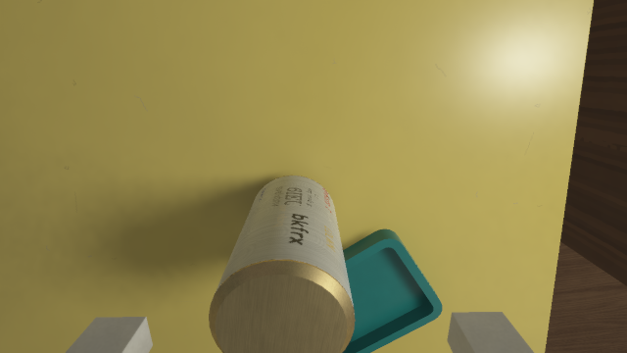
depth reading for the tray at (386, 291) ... 275 mm
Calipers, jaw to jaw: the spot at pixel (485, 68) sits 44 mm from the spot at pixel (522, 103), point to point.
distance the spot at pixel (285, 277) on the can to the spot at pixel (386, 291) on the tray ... 193 mm
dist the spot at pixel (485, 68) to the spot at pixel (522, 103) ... 44 mm
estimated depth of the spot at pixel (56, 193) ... 268 mm
